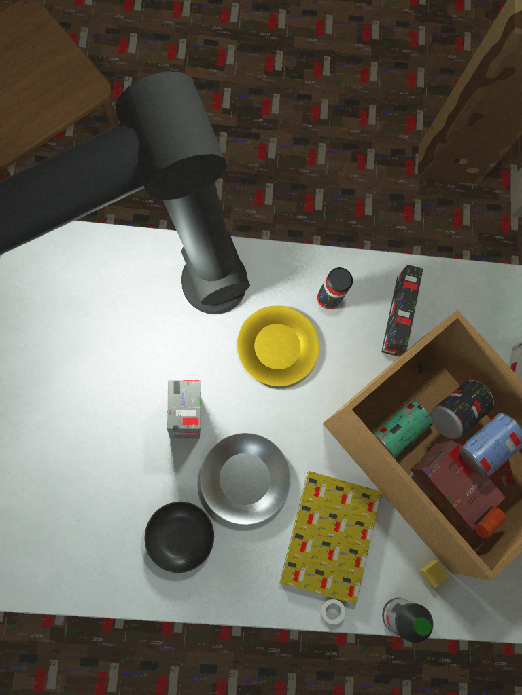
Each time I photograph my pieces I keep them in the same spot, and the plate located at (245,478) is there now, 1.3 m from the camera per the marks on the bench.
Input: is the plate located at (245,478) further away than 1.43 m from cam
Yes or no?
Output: no
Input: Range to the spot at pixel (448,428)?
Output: 1.21 m
